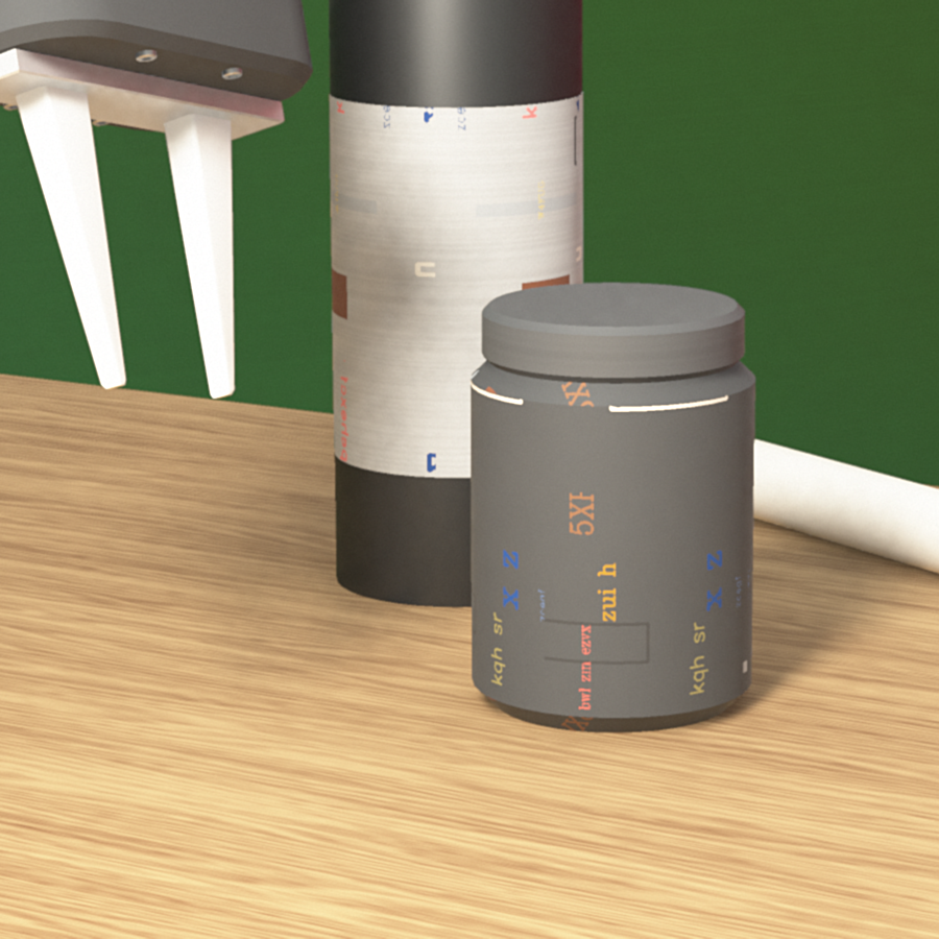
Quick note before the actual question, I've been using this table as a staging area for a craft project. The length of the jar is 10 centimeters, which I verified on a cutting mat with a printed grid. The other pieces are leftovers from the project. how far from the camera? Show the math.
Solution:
Physical size ≈ 10.0 cm (given)
Edge pixels: (612, 283), (612, 732)
Size in the image = 732 - 283 = 449 px
Focal length ≈ 3680 px
Depth = focal length × physical size / size in the image = 3680 × 10.0 / 449 = 82.0 cm
